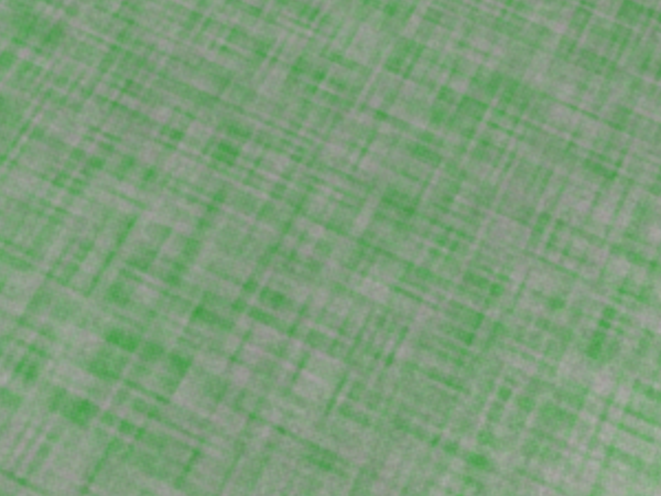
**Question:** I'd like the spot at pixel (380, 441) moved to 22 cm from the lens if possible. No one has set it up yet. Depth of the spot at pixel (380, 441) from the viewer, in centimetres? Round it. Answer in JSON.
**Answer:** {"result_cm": 21}

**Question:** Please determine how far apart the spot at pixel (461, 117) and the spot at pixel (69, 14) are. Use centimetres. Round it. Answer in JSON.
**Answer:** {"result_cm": 9}

